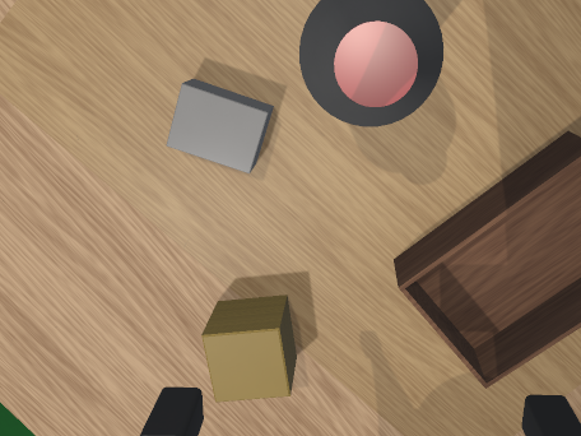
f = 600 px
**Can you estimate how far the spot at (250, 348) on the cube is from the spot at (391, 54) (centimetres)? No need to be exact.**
Approx. 26 cm.

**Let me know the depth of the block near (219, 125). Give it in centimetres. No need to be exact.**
Approx. 39 cm.

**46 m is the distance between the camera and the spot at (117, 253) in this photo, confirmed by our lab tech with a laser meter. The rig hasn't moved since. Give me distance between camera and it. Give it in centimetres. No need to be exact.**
I think there's been a mix-up: it looks like 46 cm, not 46 m.

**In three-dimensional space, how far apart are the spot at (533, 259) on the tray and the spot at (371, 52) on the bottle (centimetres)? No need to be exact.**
Approx. 27 cm.

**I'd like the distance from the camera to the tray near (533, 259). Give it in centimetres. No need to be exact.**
Approx. 43 cm.

